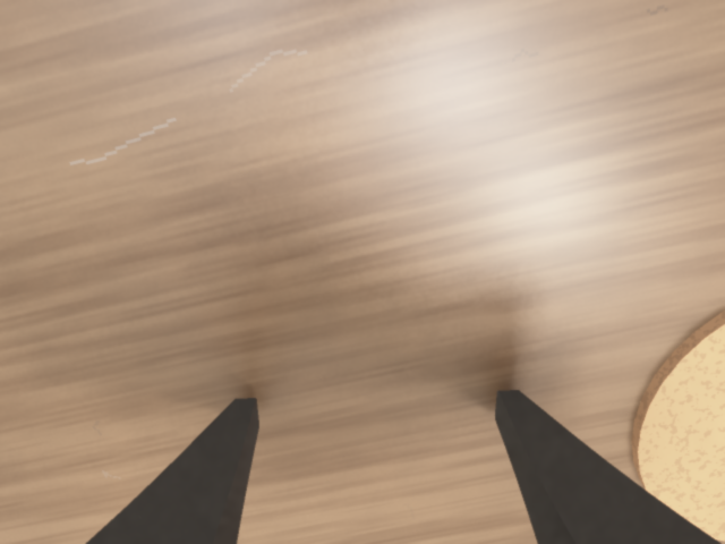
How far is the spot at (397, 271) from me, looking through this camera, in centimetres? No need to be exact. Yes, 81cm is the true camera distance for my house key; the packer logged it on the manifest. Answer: Close to 14cm.
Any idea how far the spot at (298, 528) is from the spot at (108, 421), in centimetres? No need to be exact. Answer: Straight line: 7cm.
